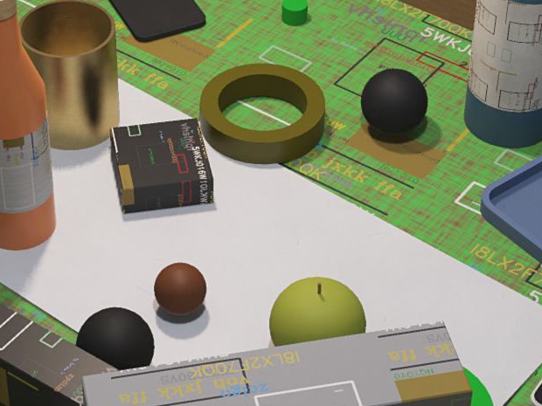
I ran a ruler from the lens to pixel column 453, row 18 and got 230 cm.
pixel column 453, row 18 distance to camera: 230 cm.
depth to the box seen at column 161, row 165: 105 cm.
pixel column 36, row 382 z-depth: 87 cm.
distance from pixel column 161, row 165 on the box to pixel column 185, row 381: 39 cm.
